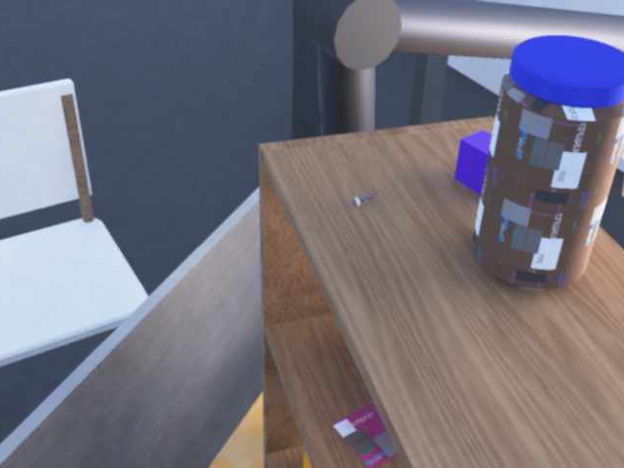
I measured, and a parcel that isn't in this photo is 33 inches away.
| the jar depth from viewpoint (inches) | 17.4 |
